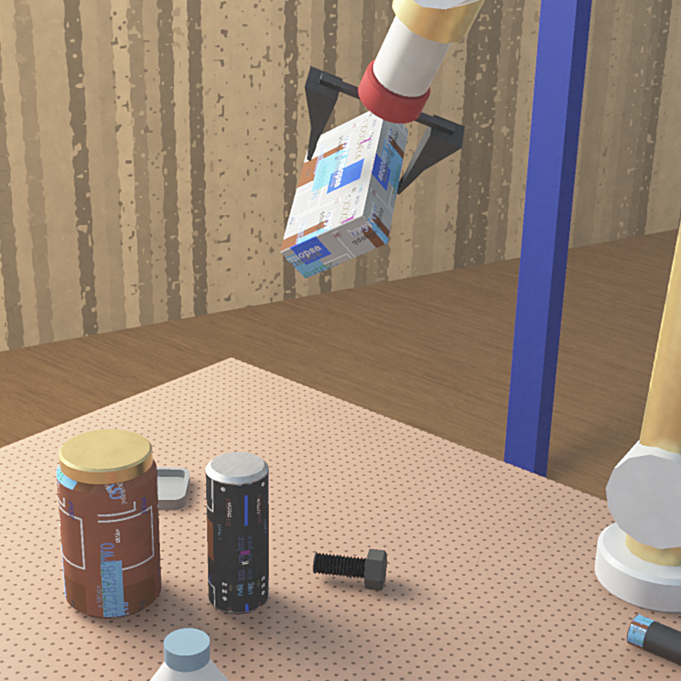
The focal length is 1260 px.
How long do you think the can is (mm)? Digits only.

140

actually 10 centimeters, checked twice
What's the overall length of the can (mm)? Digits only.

100

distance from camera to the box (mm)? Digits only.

824

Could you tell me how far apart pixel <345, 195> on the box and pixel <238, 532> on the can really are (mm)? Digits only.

230

